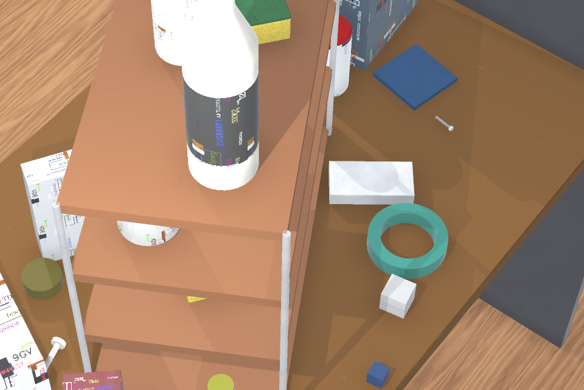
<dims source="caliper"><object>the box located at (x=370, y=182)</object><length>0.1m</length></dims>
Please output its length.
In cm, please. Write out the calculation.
Real span = 10.0 cm (as stated)
No estimate is needed, so the answer is 10.0 cm.
